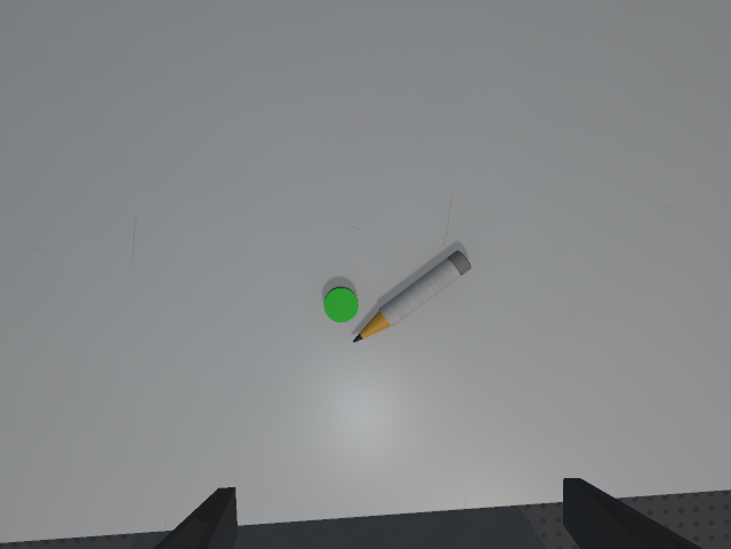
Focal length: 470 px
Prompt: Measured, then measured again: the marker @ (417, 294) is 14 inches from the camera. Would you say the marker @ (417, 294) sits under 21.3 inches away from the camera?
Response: Yep

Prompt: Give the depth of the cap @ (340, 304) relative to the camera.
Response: About 14 inches

